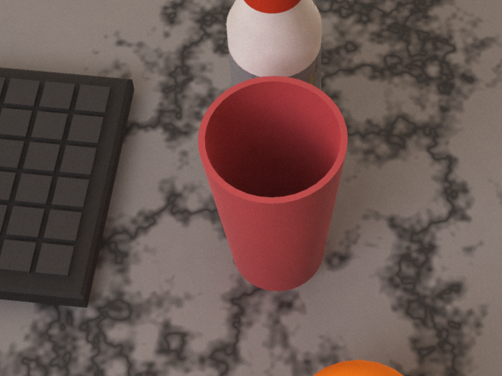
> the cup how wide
About 0.062 metres
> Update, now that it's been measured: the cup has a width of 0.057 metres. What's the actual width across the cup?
0.057 metres
